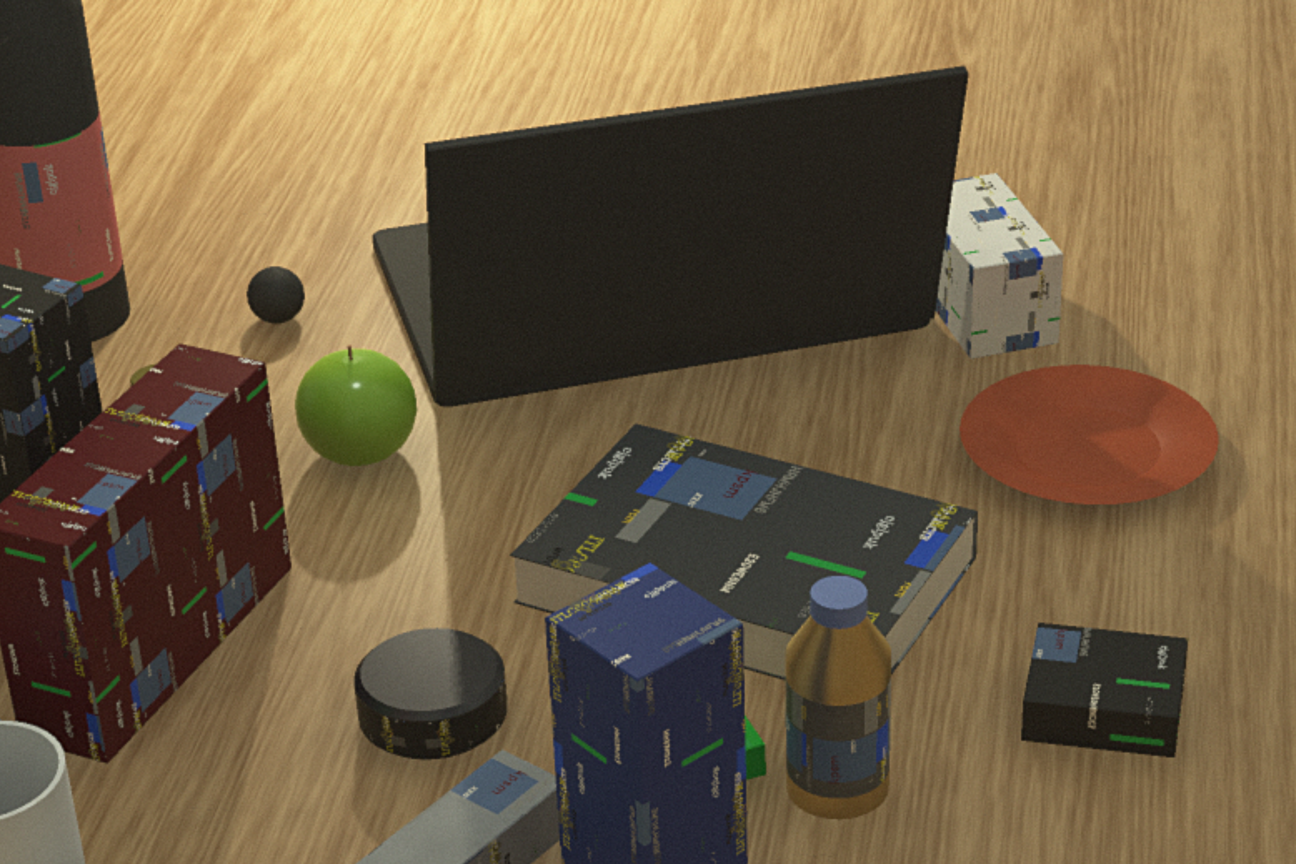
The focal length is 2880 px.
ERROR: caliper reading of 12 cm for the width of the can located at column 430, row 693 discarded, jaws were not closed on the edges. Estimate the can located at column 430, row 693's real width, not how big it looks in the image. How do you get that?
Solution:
Distance ≈ 161.5 cm
Opposite edges: (357, 701), (505, 685)
Span in the image = sqrt((505 - 357)^2 + (701 - 685)^2) = 149 px
Real span = distance * span in the image / focal length = 161.5 * 149 / 2880 = 8.4 cm
